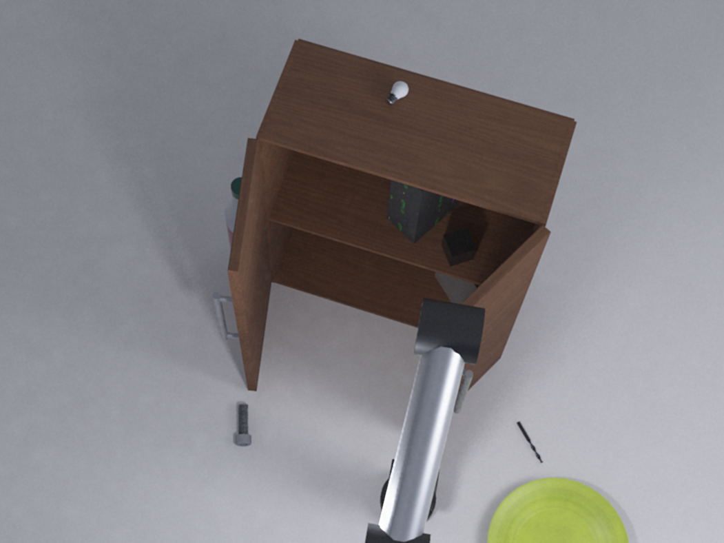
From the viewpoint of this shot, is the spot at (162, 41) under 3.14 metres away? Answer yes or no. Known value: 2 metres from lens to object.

yes

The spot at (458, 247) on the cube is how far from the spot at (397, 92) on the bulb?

0.24 metres

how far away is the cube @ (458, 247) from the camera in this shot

1.61 metres

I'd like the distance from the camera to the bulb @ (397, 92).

1.46 metres

